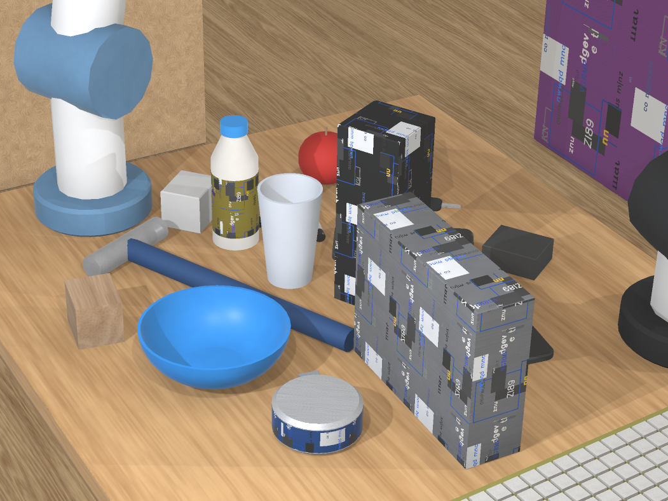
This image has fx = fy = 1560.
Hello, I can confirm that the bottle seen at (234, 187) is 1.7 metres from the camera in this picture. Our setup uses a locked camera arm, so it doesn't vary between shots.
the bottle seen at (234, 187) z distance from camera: 1.7 metres
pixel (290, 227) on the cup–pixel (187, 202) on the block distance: 0.18 metres
